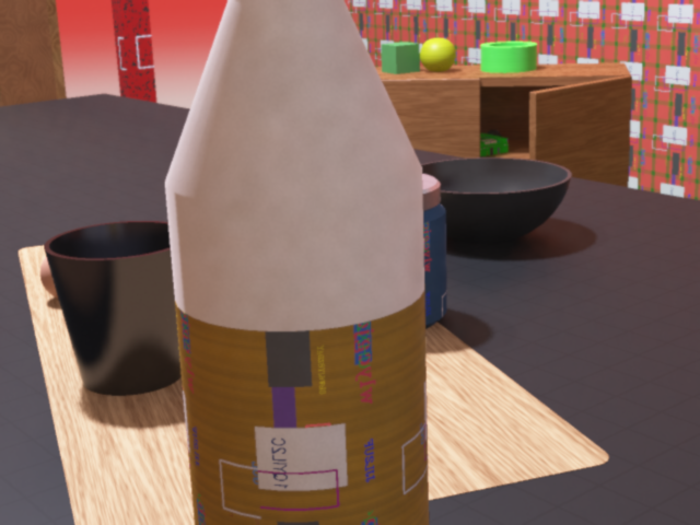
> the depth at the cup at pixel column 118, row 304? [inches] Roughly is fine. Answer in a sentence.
The scene depth at the cup at pixel column 118, row 304 is 24 inches.
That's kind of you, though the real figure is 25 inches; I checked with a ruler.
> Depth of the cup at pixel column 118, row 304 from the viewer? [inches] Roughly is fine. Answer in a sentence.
The camera is separated from the cup at pixel column 118, row 304 by 25 inches.
